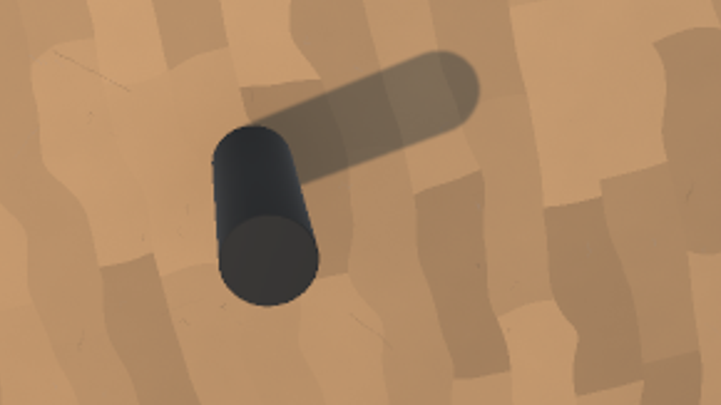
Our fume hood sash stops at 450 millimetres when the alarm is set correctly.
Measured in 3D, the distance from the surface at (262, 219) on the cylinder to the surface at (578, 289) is 155 millimetres.
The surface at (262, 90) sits 366 millimetres from the camera.
